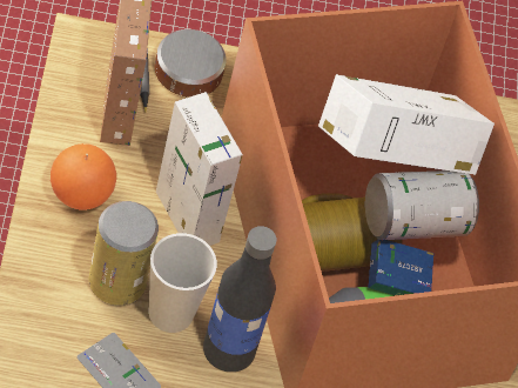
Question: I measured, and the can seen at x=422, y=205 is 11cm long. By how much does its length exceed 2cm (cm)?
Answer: 9cm

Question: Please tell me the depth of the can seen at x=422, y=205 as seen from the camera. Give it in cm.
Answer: 198cm

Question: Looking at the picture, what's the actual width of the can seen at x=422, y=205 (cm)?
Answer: 6cm

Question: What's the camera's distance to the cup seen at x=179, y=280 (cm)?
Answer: 204cm

